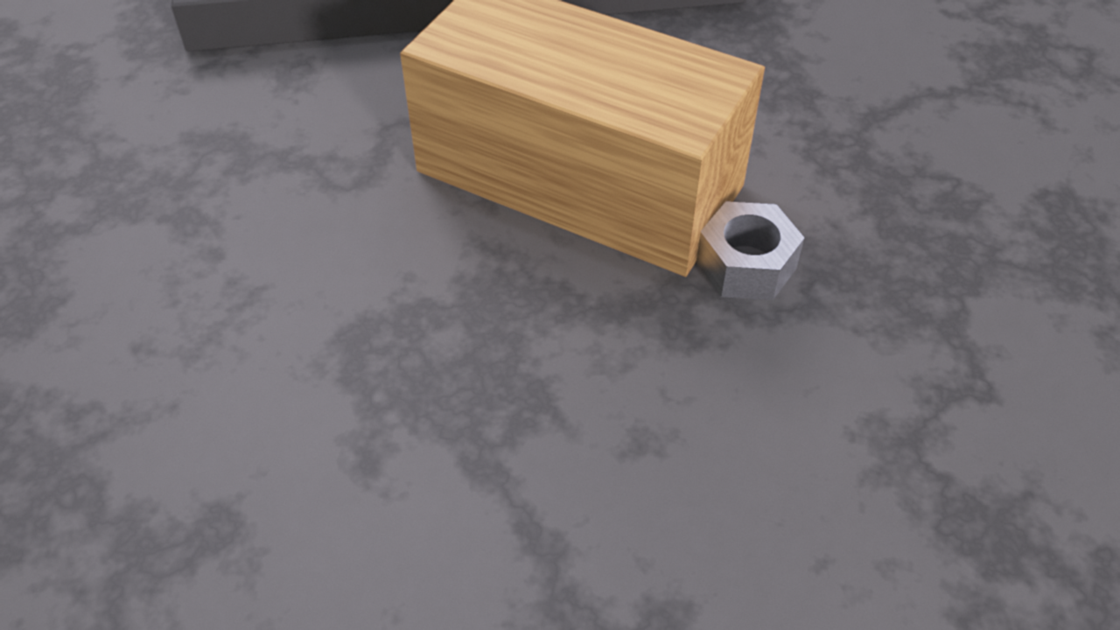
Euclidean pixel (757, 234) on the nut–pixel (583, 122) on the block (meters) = 0.07
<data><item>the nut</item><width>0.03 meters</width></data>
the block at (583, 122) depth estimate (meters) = 0.31
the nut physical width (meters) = 0.03
